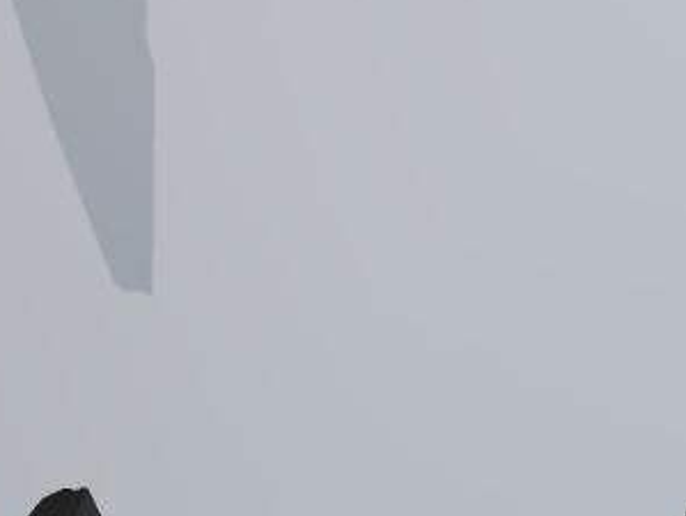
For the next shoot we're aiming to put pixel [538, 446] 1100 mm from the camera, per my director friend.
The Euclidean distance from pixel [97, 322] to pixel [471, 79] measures 54 mm.
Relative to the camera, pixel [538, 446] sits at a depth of 109 mm.
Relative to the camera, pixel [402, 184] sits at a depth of 87 mm.
